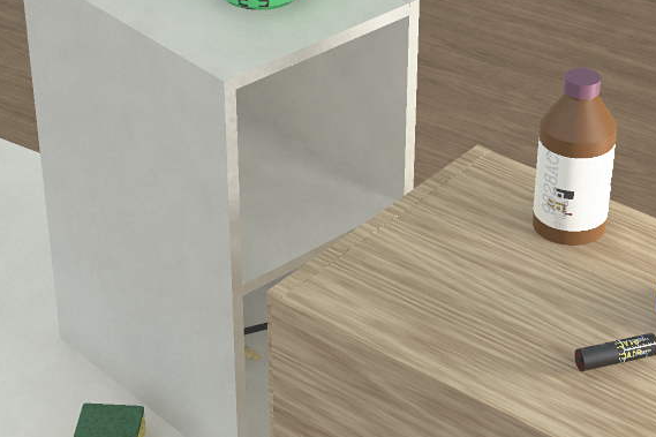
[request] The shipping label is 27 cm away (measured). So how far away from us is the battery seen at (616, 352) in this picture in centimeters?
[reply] 141
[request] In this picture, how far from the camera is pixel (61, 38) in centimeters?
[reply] 175
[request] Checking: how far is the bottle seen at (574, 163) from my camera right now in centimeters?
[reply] 151
